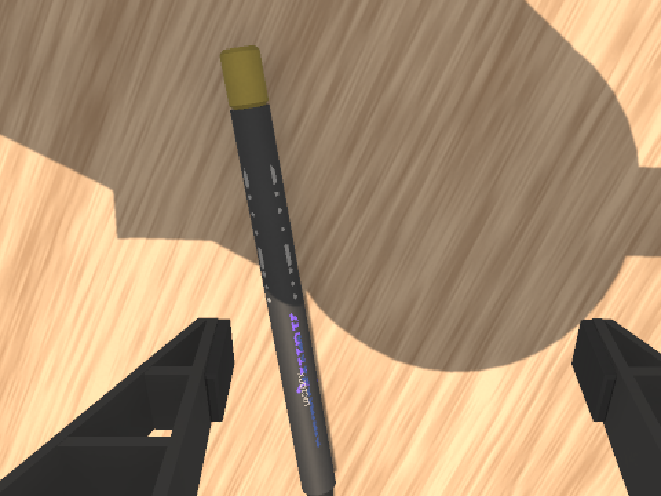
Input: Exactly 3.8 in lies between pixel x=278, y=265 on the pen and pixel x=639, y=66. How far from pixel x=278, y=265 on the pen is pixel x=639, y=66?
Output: 3.8 in.
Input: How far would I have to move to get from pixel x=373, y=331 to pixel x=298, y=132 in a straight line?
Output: 2.1 in.
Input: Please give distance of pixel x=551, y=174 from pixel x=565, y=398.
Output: 2.4 in.
